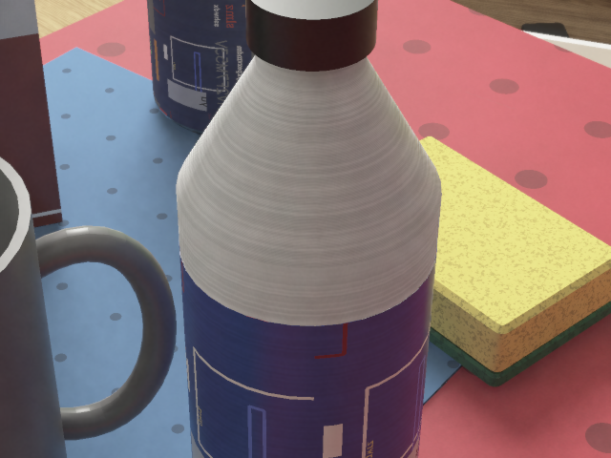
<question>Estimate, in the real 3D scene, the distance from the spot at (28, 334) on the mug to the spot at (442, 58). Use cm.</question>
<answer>33.2</answer>
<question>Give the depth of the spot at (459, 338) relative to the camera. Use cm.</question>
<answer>45.5</answer>
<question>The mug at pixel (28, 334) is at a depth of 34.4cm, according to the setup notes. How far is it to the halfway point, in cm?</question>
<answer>17.2</answer>
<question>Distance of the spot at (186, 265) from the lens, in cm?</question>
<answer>33.1</answer>
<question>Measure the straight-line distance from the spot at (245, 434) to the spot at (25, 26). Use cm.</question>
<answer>19.2</answer>
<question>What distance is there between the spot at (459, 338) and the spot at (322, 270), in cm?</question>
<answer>15.8</answer>
